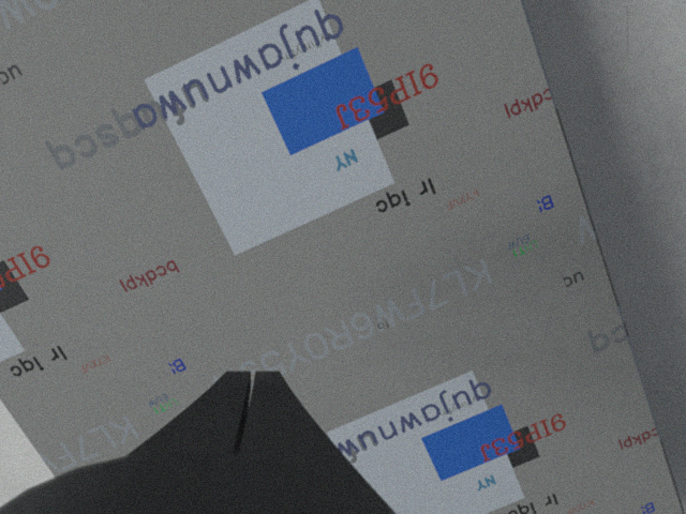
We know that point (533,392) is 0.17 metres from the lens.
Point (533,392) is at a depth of 0.17 metres.
